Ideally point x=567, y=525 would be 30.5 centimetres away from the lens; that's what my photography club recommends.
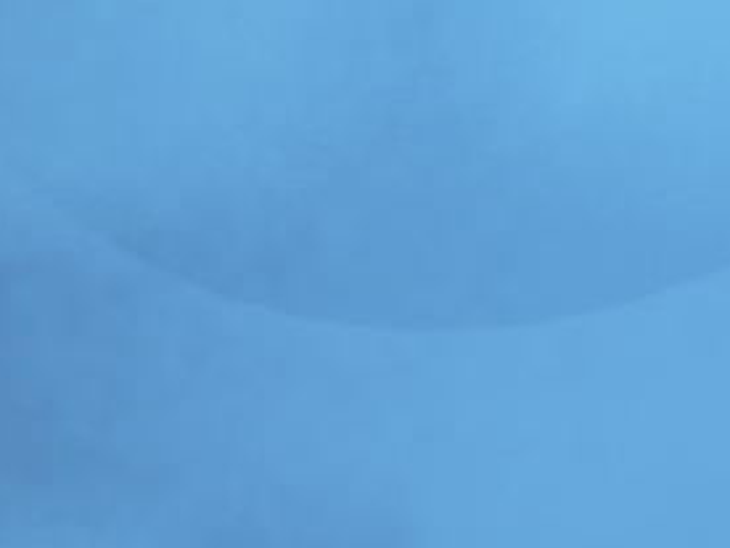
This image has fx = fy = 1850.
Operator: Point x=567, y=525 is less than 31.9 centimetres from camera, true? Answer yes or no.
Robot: Yes
